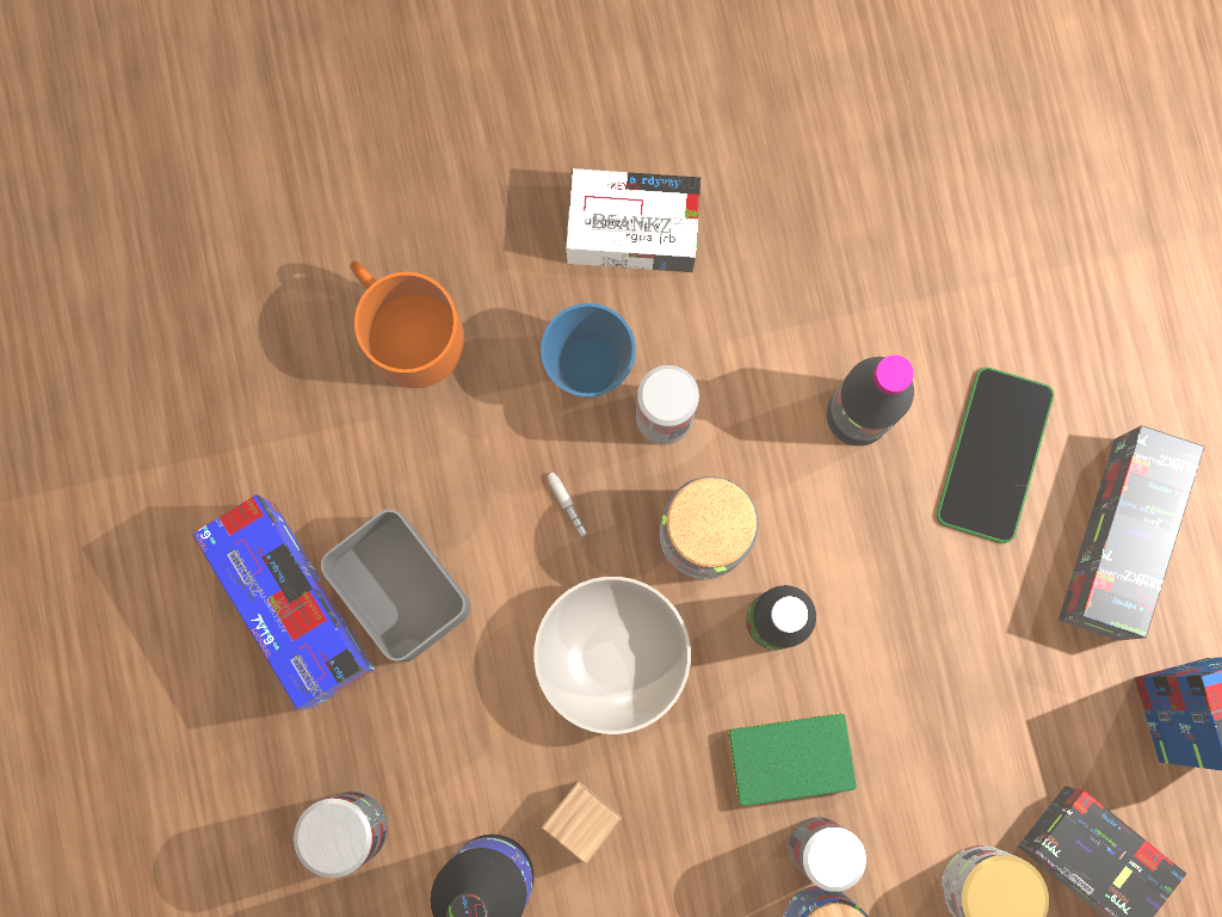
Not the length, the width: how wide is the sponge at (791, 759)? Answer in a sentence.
The sponge at (791, 759) measures 7 centimetres across.
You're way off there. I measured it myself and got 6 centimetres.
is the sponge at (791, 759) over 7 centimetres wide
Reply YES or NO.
NO
